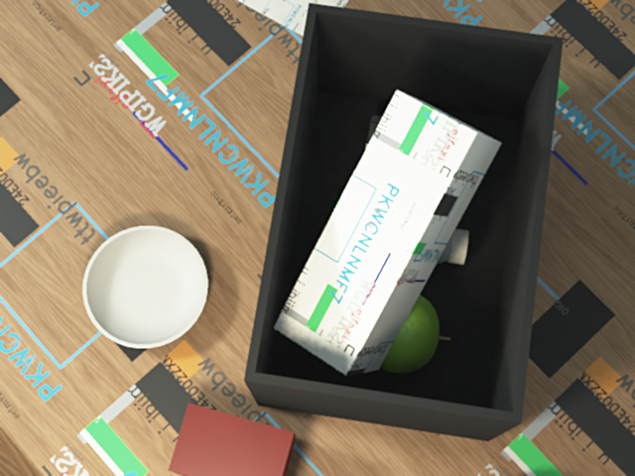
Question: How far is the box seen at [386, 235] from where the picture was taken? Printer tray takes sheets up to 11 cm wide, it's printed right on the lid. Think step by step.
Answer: True size ≈ 20.8 cm
Opposite edges: (320, 358), (449, 116)
Size in the image = √((449 − 320)² + (358 − 116)²) = 274 px
Focal length ≈ 1120 px
Depth = focal length × true size ÷ size in the image = 1120 × 20.8 ÷ 274 = 85.0 cm
